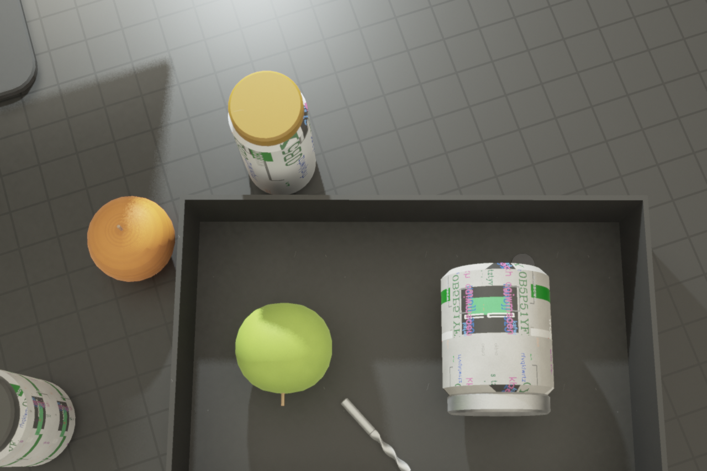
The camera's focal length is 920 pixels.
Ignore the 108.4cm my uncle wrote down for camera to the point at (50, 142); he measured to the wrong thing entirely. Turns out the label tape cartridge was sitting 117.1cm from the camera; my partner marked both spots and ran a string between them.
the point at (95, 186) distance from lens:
83.4cm.
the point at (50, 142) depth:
84.4cm.
